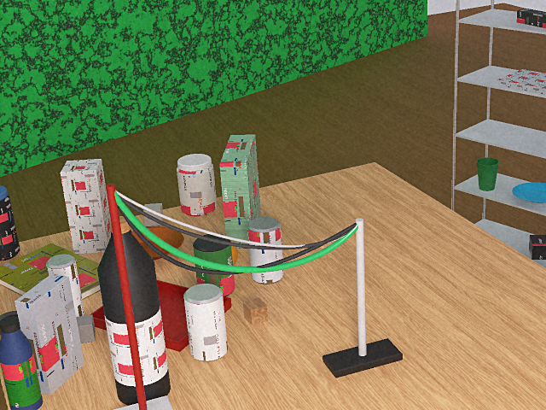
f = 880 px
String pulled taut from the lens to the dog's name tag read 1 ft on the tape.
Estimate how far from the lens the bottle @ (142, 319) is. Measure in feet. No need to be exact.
The distance between the lens and the bottle @ (142, 319) is 4 ft.
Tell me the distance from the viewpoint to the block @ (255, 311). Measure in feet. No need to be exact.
Measured from the camera, the block @ (255, 311) is 5 ft away.
